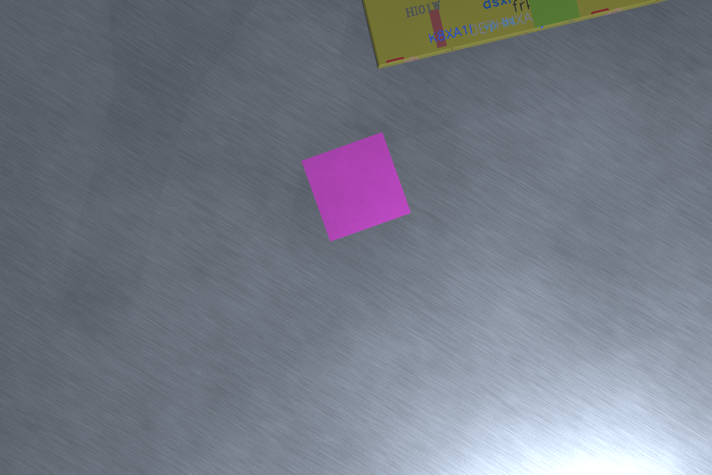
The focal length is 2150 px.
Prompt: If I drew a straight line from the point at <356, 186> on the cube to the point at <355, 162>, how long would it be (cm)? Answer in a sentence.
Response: From the point at <356, 186> on the cube to the point at <355, 162> it is 1.2 centimeters.

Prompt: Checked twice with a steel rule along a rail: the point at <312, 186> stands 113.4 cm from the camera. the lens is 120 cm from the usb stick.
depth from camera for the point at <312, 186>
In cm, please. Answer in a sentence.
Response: The scene depth at the point at <312, 186> is 113.4 centimeters.

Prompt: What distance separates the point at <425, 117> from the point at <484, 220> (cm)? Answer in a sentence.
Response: The direct distance between the point at <425, 117> and the point at <484, 220> works out to 6.5 centimeters.

